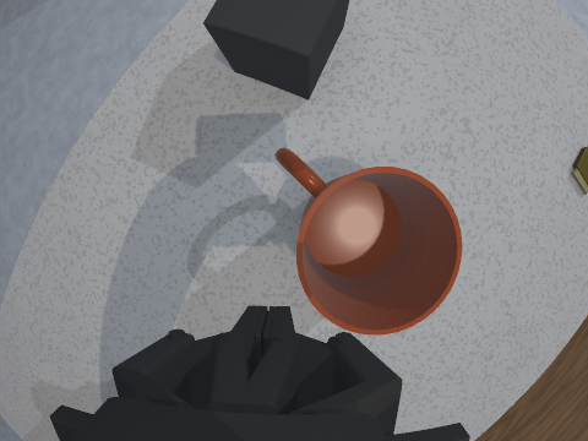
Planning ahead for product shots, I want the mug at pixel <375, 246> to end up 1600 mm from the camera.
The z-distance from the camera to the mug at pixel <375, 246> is 260 mm.
